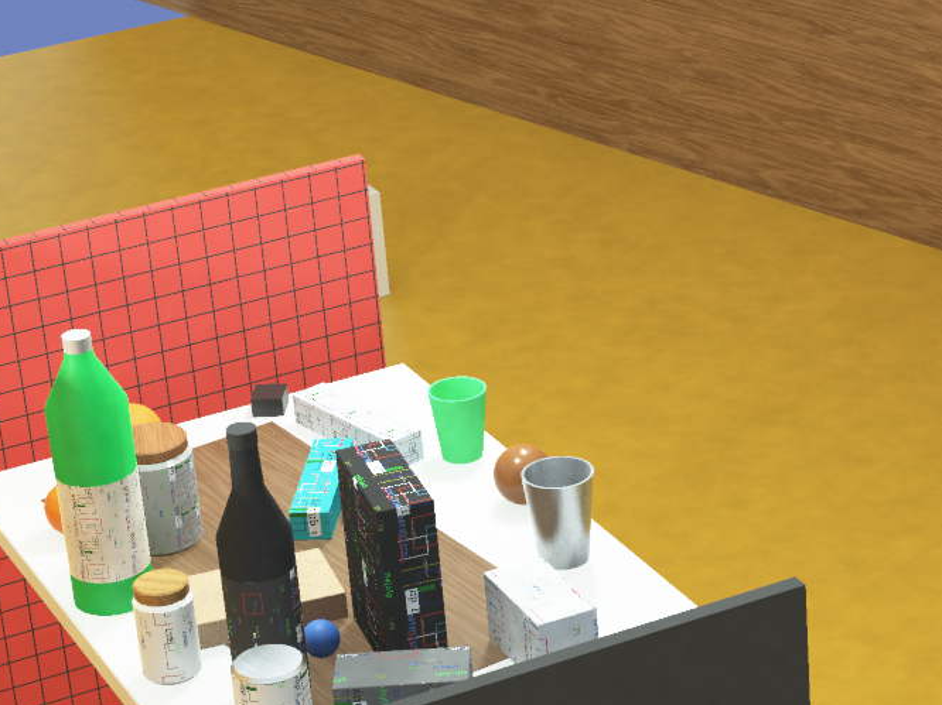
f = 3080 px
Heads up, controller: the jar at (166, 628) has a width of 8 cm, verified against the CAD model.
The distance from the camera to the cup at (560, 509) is 425 cm.
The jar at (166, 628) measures 8 cm across.
